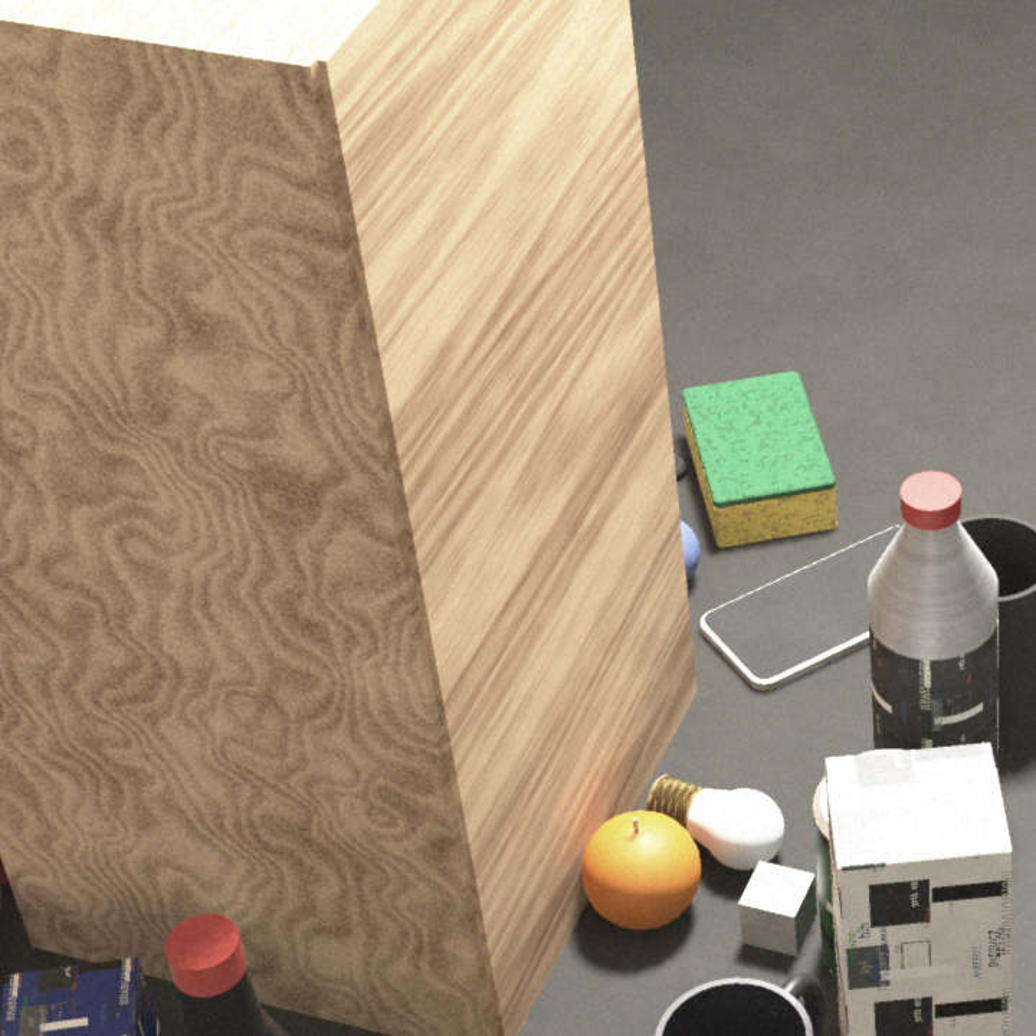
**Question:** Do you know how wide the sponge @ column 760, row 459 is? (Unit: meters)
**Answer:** 0.08

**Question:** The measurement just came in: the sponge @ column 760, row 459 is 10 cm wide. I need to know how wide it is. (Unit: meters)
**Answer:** 0.1

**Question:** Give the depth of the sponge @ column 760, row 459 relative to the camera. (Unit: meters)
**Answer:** 2.12

